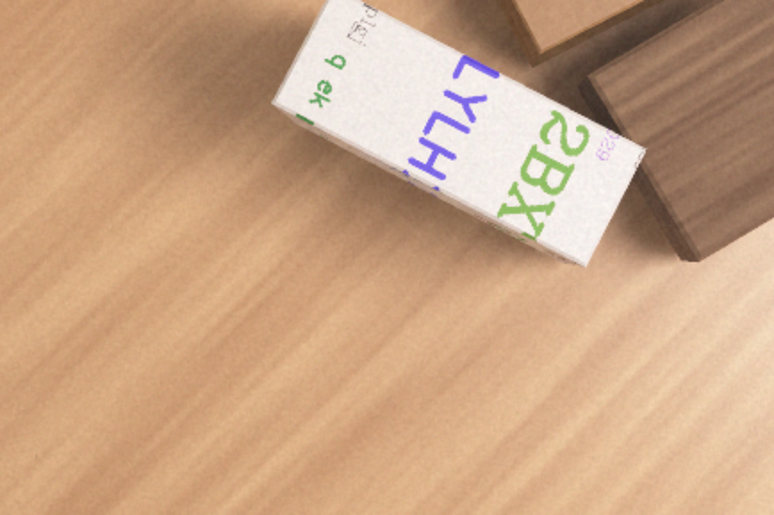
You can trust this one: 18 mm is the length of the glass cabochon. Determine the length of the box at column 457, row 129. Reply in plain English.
74 mm or so.
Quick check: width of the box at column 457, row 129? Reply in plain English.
Maybe 29 mm.
